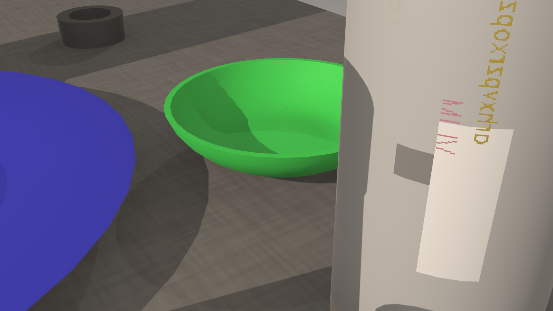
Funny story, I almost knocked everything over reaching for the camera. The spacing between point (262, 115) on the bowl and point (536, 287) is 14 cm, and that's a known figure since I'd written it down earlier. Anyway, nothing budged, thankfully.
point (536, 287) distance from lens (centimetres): 9.9
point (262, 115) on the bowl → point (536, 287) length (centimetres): 14
